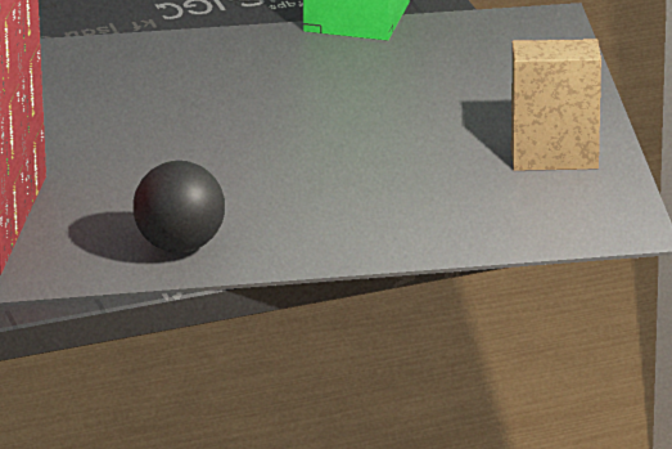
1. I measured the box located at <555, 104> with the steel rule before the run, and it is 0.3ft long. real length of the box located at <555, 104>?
It's 0.3ft long.
